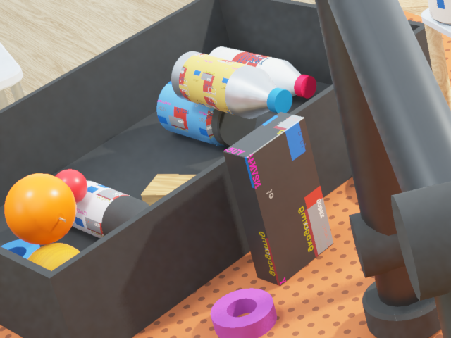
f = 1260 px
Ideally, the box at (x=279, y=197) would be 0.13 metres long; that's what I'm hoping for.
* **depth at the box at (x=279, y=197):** 1.32 metres
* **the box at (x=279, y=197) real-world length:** 0.17 metres
